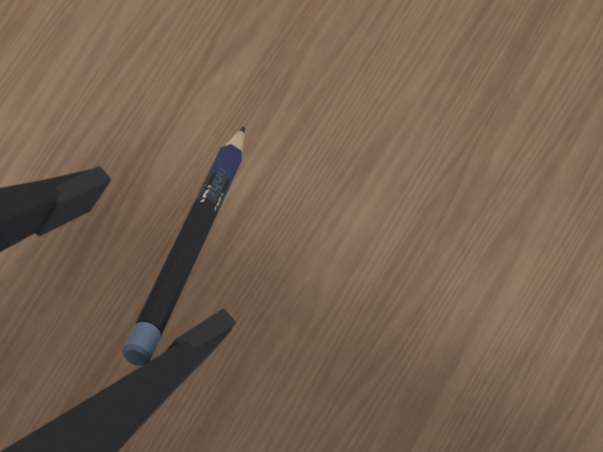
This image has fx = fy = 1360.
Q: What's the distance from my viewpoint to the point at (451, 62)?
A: 158.4 cm
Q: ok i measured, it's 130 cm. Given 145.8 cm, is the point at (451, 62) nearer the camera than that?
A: yep
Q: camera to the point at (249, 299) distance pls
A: 123.4 cm
